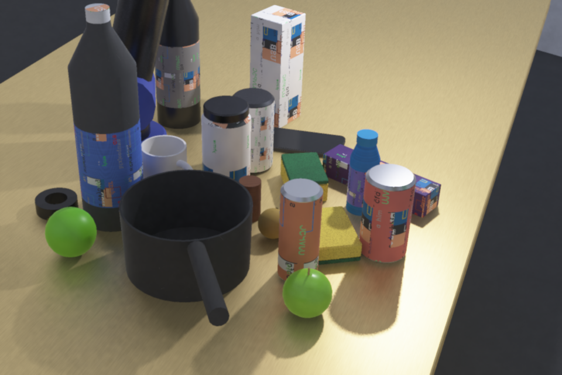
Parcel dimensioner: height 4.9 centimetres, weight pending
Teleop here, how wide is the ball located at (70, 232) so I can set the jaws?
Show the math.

Distance ≈ 109.9 cm
Edges: (45, 232), (96, 232)
Size in pixels = 96 − 45 = 51 px
Focal length ≈ 840 px
True size = distance × size in pixels / focal length = 109.9 × 51 / 840 = 6.7 cm
